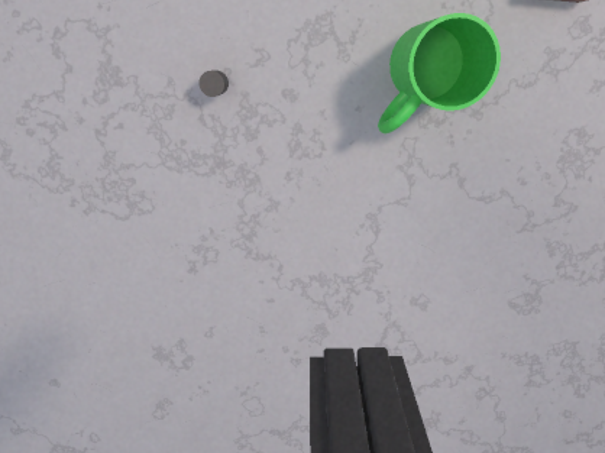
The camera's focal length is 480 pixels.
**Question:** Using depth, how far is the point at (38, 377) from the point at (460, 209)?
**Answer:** approximately 488 mm

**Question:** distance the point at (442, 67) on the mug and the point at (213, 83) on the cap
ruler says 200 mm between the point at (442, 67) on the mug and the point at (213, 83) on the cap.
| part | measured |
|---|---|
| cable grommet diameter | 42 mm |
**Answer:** 200 mm

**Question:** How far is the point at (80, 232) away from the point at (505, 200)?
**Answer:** approximately 422 mm

